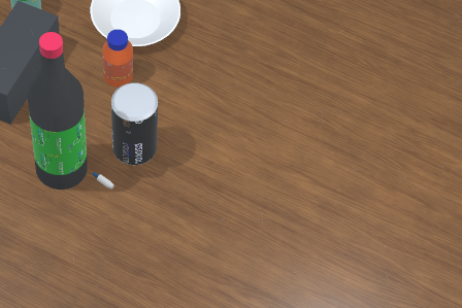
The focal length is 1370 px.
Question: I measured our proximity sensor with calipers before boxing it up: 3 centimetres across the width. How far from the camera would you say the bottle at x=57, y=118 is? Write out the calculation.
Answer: Real size ≈ 7.4 cm
Edge pixels: (29, 112), (83, 108)
Size in pixels = sqrt((83 - 29)^2 + (112 - 108)^2) = 54 px
Depth = focal length * real size / size in pixels = 1370 * 7.4 / 54 = 187.7 cm
